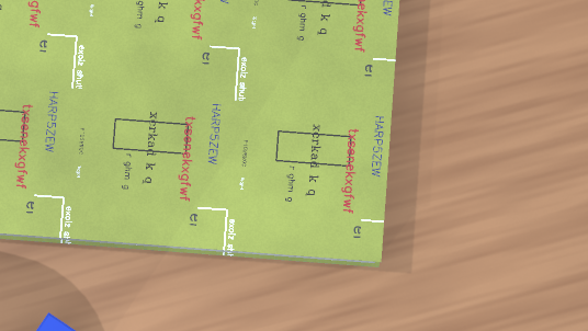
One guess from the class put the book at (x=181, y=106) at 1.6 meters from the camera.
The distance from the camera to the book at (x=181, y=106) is 1.8 meters.
